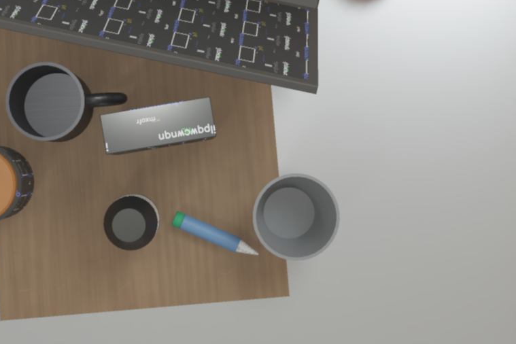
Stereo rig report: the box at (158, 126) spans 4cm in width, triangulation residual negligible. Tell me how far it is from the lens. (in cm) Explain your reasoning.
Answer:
Real size = 4.0 cm, as given
Opposite edges: (154, 105), (161, 147)
Apparent size = √((161 - 154)² + (147 - 105)²) = 43 px
Focal length ≈ 1190 px
Distance = focal length · real size / apparent size = 1190 · 4.0 / 43 = 110.7 cm
